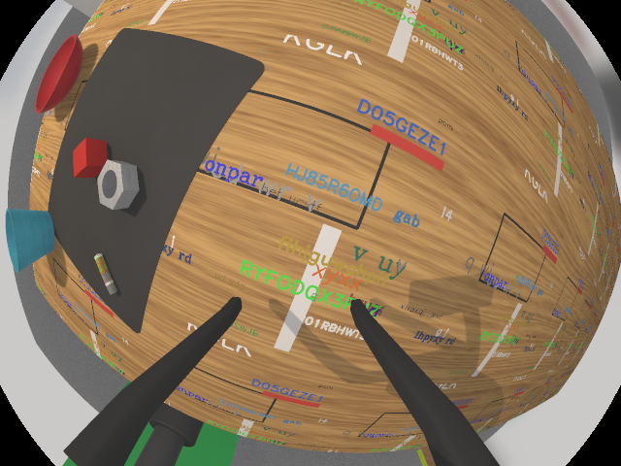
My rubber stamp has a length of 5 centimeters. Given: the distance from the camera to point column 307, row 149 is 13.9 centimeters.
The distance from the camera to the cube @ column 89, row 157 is 11.1 centimeters.
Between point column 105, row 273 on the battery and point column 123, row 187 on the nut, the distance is 10.4 centimeters.
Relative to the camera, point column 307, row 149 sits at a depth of 13.9 centimeters.
